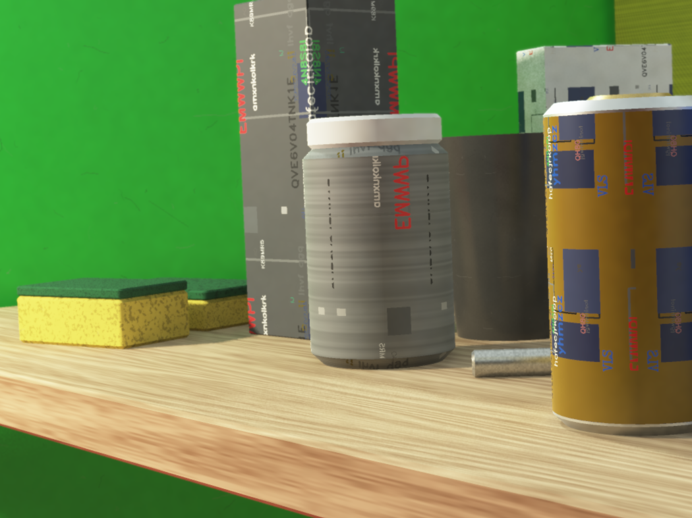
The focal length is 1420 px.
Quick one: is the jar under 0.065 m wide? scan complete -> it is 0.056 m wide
Yes.
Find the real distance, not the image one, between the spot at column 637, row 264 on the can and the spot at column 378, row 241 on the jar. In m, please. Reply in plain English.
0.158 m
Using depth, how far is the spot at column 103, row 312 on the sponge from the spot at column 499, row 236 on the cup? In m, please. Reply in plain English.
Straight line: 0.181 m.
